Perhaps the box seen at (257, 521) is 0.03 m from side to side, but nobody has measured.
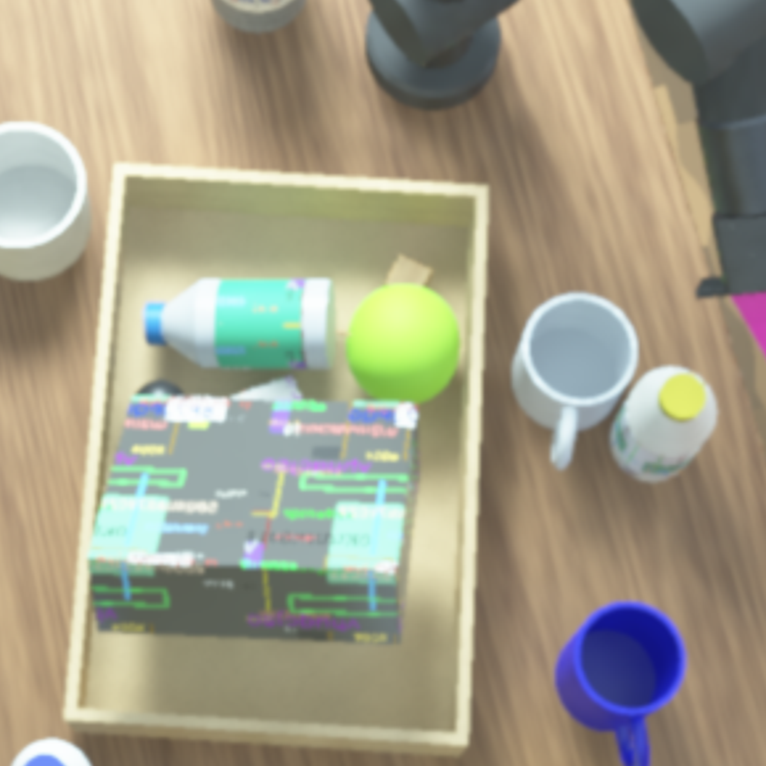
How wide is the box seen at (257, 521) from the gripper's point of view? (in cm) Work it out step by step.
Depth ~ 147.4 cm
Endpoints: (100, 511), (412, 524)
Size in pixels = sqrt((412 - 100)**2 + (524 - 511)**2) = 312 px
Focal length ~ 2370 px
True size = depth * size in pixels / focal length = 147.4 * 312 / 2370 = 19.4 cm
